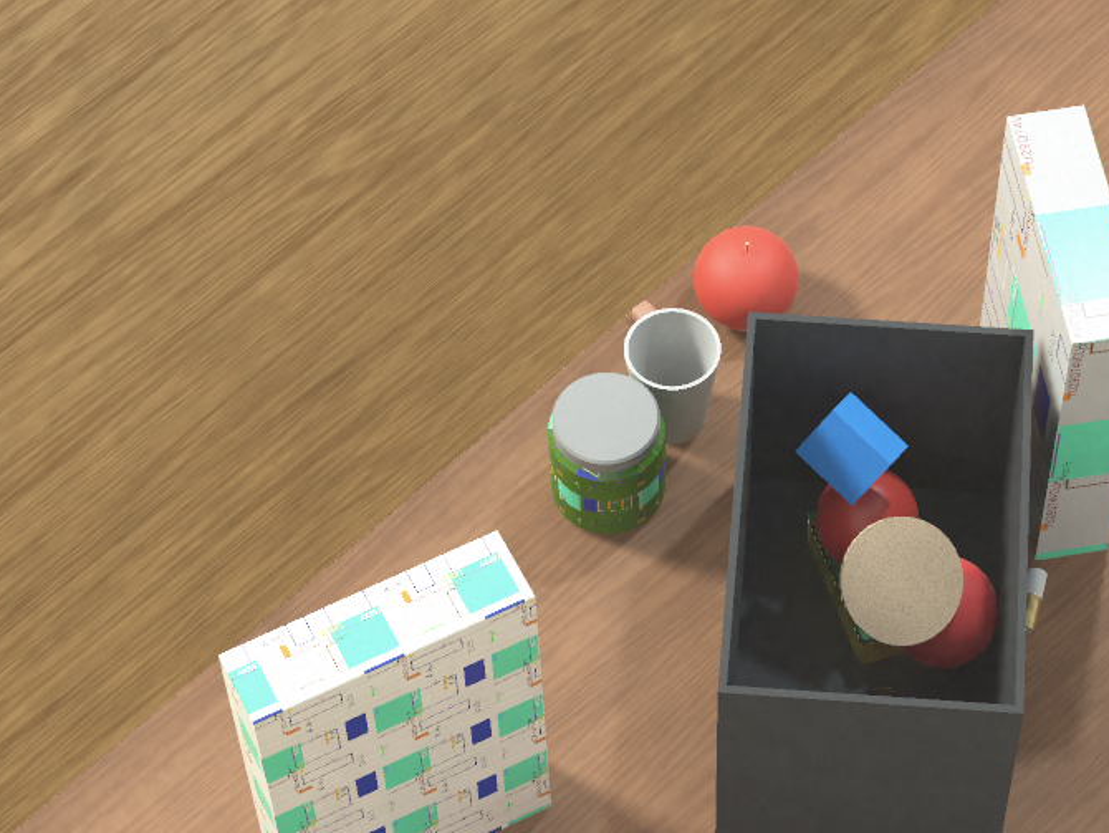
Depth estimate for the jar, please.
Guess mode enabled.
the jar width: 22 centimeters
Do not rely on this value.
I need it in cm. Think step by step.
Physical span ~ 8.3 cm
Opposite edges: (550, 452), (664, 452)
Span in pixels = 664 - 550 = 114 px
Focal length ~ 3440 px
Depth = focal length * physical span / span in pixels = 3440 * 8.3 / 114 = 250.5 cm
